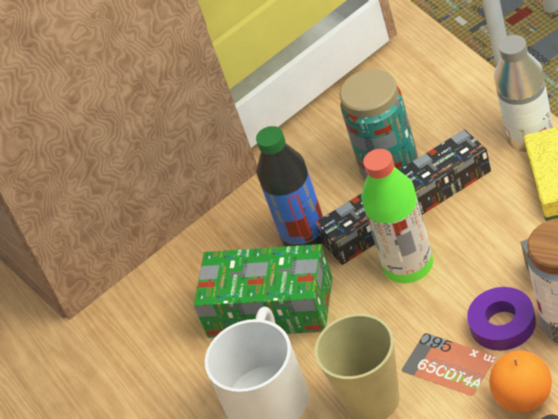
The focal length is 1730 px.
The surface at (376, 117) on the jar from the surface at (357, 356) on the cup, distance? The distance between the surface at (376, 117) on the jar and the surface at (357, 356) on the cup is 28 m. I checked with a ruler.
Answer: 28 m can't be right. It looks like about 28 centimeters.
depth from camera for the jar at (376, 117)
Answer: Around 192 centimeters
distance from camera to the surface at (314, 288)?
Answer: Around 185 centimeters
